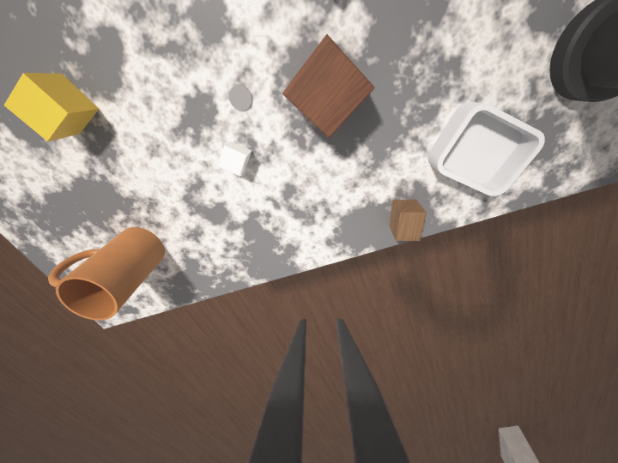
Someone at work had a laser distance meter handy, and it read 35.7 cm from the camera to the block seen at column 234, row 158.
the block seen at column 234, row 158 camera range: 35.7 cm
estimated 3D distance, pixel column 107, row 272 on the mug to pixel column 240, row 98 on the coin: 28.9 cm
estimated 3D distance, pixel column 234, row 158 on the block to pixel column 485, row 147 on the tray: 33.6 cm
